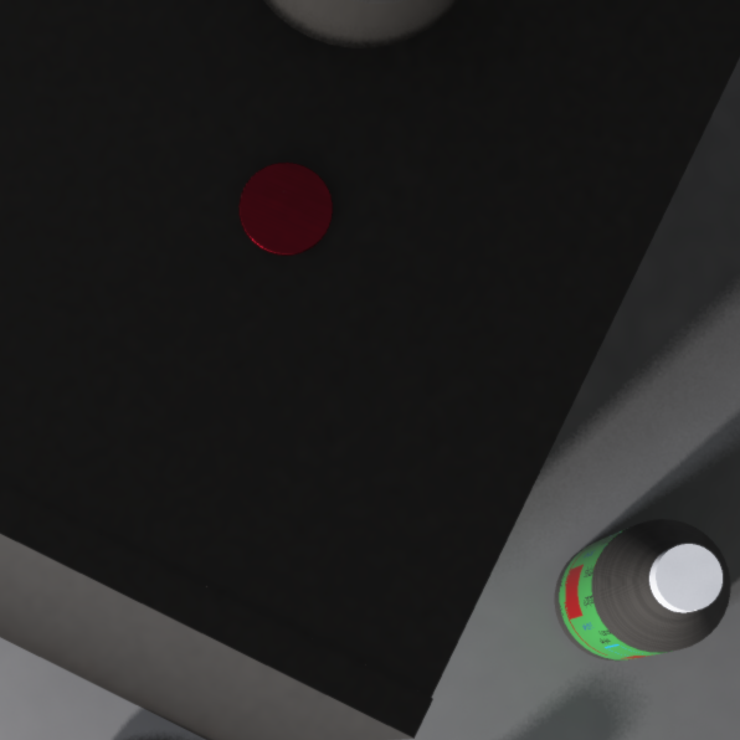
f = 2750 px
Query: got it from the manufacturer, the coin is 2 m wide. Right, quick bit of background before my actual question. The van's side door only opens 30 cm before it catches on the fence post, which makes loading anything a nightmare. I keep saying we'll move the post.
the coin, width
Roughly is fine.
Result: 2 m can't be right. It looks like about 2 cm.
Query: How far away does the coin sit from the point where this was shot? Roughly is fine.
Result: 67 cm
